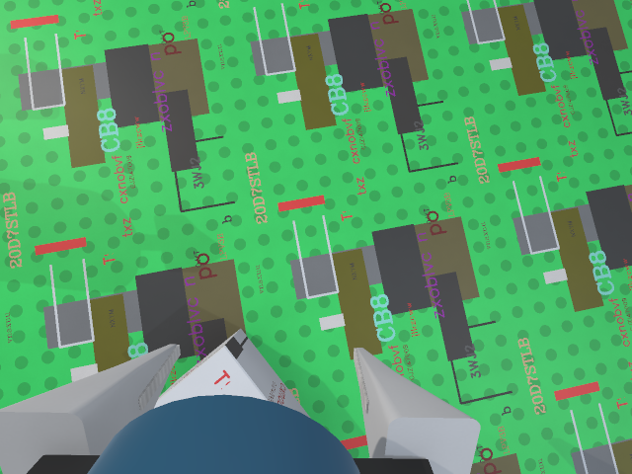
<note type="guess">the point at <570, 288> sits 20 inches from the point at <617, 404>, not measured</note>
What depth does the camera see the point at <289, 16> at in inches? 9.5
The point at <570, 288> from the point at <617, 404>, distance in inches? 3.8
